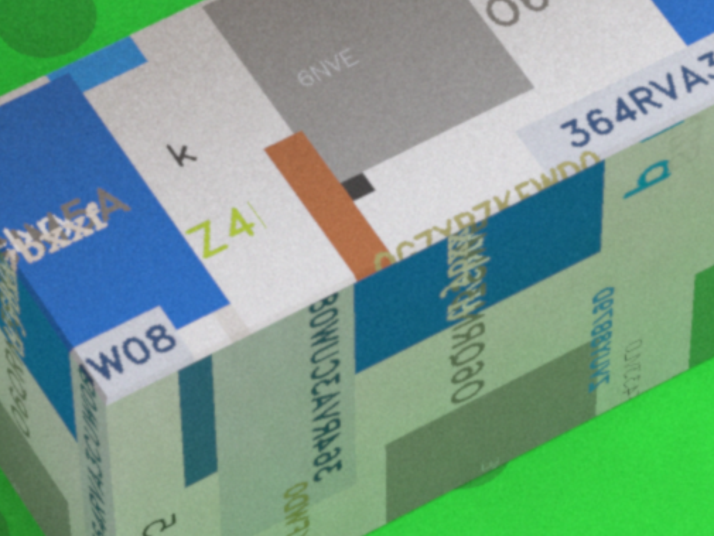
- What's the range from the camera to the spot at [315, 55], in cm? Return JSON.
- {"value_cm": 94.1}
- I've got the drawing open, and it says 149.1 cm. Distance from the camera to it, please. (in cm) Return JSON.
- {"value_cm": 149.1}
